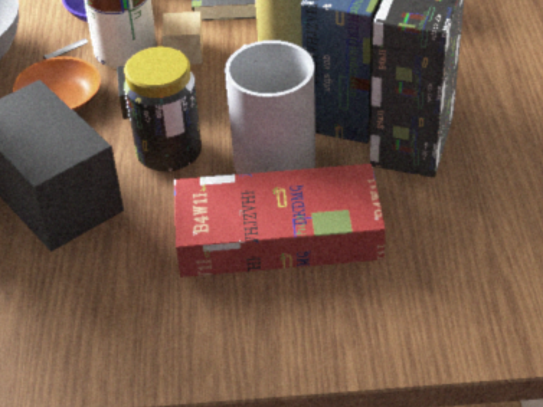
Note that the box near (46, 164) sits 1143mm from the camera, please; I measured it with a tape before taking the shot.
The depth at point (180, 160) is 1250mm.
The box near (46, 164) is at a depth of 1143mm.
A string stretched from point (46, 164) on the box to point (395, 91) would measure 359mm.
